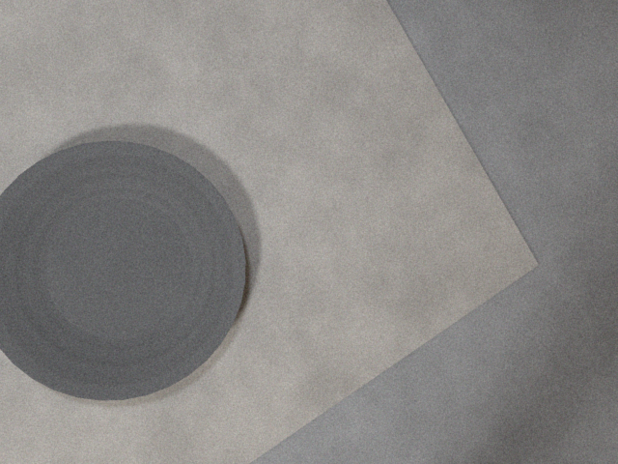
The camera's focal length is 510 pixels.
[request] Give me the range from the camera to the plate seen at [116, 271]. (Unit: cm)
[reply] 43 cm
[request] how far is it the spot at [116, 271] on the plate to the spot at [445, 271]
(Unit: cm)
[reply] 29.6 cm
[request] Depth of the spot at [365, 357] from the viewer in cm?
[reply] 46.7 cm
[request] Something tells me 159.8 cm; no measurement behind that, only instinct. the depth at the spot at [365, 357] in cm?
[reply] 46.7 cm
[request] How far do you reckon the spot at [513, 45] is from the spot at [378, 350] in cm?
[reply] 32.3 cm
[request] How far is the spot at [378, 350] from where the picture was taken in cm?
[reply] 46.9 cm
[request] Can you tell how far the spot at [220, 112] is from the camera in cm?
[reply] 45.1 cm
